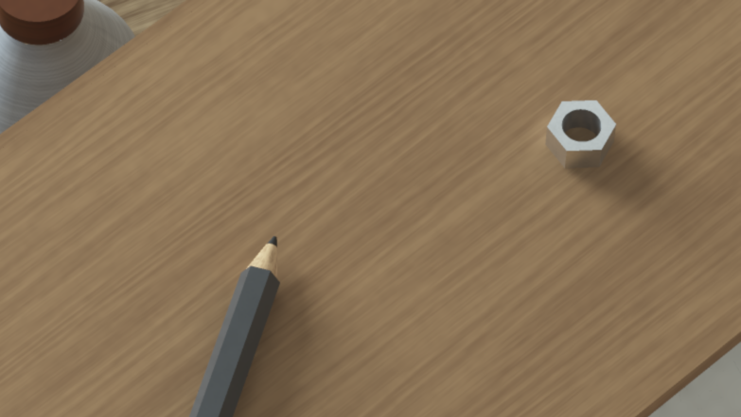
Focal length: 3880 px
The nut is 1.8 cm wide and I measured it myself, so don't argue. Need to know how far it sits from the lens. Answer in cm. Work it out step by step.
True span = 1.8 cm (given)
Edge pixels: (546, 134), (614, 134)
Span in pixels = 614 - 546 = 68 px
Depth = focal length × true span / span in pixels = 3880 × 1.8 / 68 = 102.7 cm
